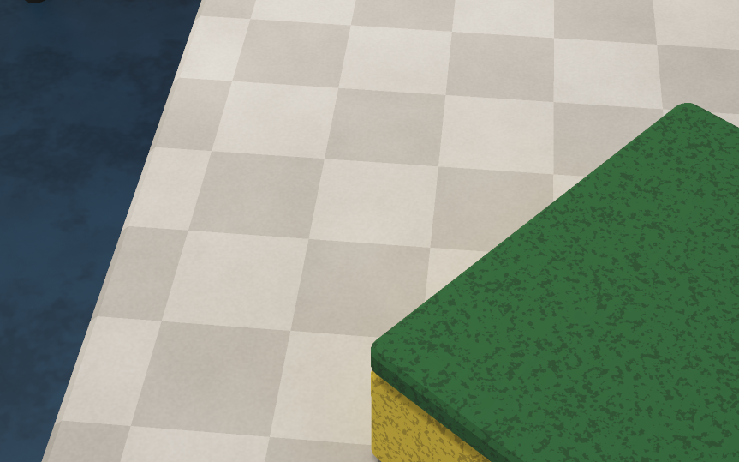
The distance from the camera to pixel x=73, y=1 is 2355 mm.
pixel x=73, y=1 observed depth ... 2355 mm
